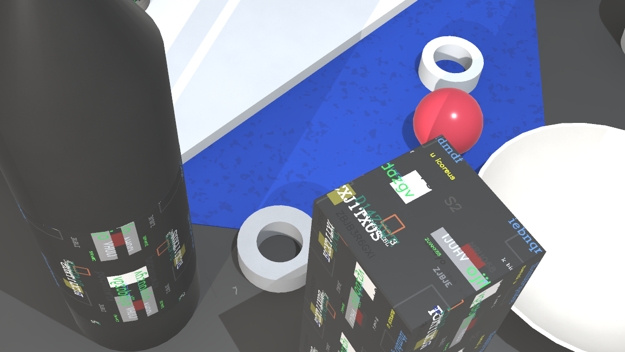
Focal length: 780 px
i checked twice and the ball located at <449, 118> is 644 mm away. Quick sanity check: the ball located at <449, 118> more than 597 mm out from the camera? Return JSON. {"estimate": true}
